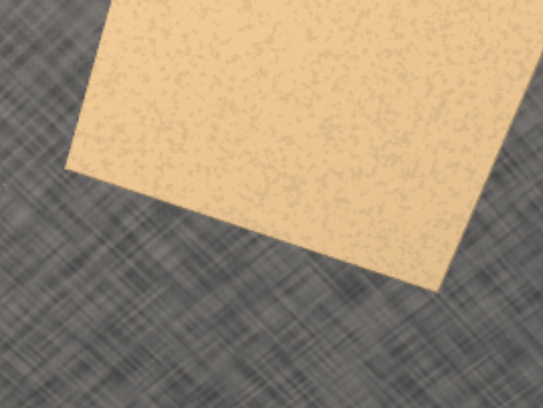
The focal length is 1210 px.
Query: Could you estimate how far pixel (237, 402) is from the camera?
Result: 46.9 cm
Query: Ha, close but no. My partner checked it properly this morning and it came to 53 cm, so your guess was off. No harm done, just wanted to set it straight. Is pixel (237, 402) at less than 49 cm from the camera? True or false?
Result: false
